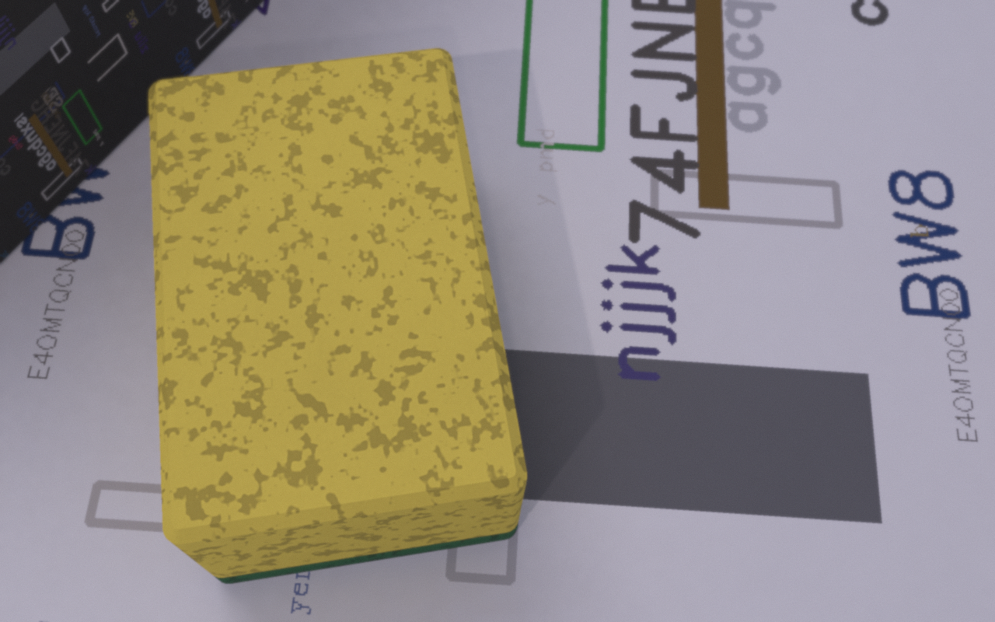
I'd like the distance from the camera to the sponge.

Approx. 7.2 inches

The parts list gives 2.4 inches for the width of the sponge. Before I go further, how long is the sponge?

Approx. 4 inches

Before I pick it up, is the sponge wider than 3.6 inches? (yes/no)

No

